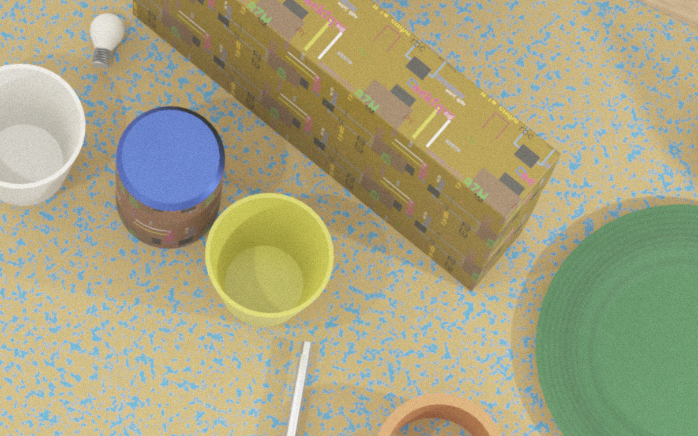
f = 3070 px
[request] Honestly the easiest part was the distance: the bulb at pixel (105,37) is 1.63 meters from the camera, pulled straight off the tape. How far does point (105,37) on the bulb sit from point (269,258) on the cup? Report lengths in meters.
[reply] Straight line: 0.15 meters.
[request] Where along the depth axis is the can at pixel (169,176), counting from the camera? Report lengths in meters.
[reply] The depth is 1.54 meters.
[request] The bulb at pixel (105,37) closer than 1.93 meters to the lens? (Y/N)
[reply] Y
